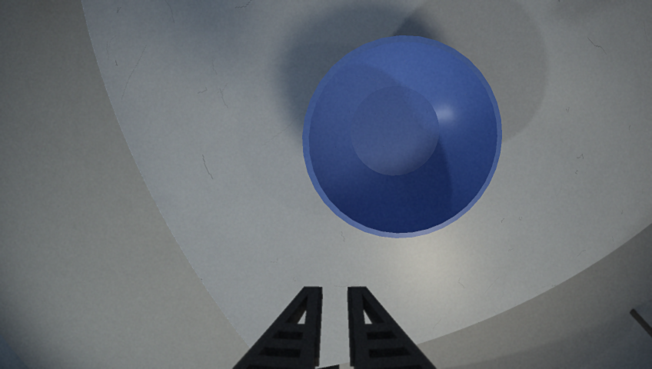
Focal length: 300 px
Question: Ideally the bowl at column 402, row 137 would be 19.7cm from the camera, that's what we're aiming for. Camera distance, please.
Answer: 16.6cm.

